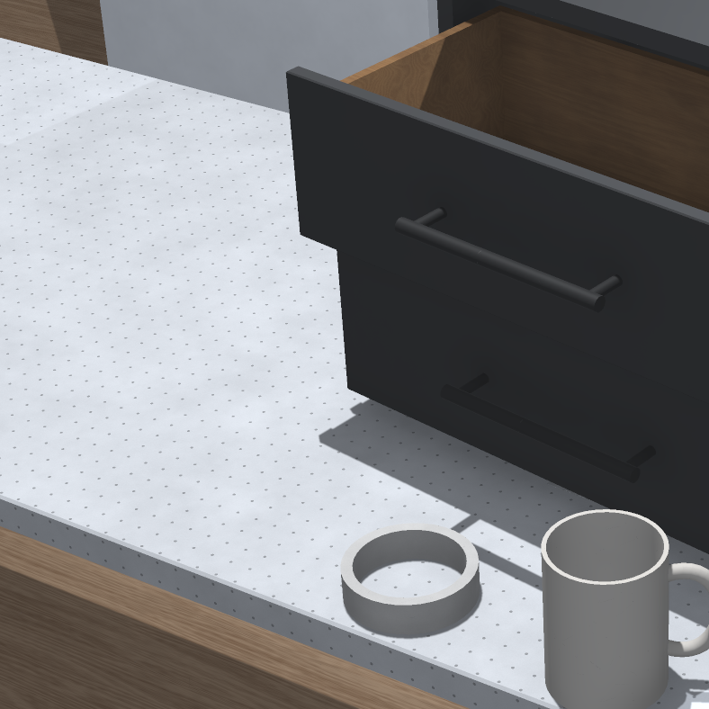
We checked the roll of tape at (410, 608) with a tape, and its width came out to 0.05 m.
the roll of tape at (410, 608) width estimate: 0.05 m
